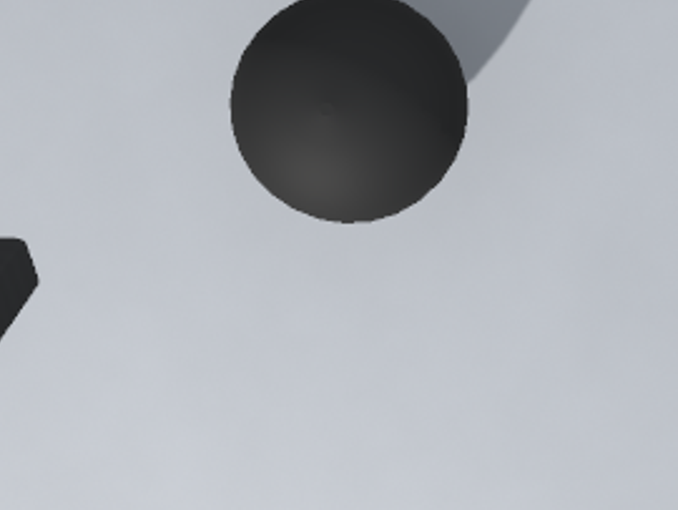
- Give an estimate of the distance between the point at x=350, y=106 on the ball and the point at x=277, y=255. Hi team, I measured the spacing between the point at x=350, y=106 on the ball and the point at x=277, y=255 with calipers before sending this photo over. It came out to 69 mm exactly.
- 69 mm
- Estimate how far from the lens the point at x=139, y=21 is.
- 234 mm
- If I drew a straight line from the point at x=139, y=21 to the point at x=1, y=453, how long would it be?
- 114 mm
